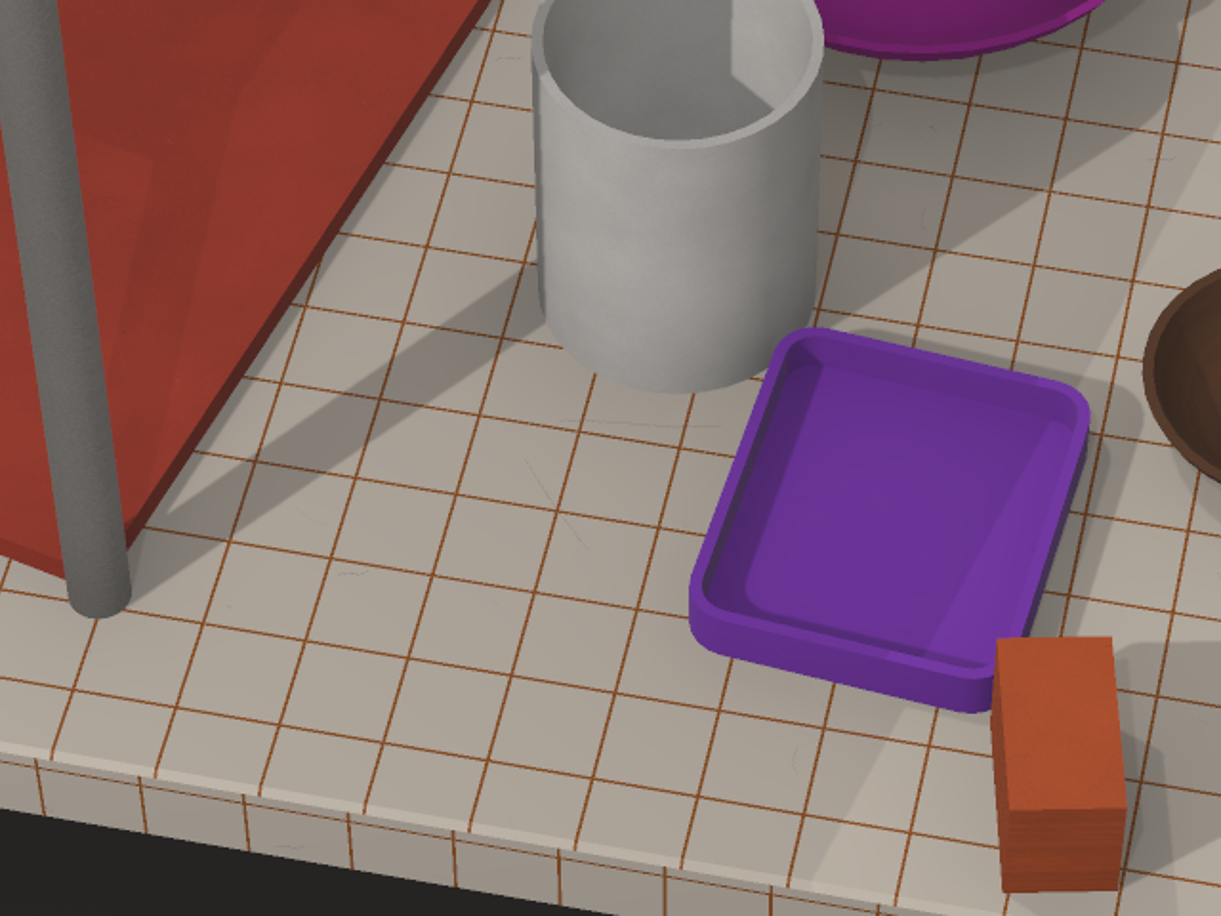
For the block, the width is 0.03 metres.
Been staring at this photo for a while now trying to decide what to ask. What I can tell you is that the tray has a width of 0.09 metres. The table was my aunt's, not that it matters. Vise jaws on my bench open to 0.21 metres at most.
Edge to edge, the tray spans 0.09 metres.
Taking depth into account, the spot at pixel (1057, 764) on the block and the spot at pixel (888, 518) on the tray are 0.12 metres apart.
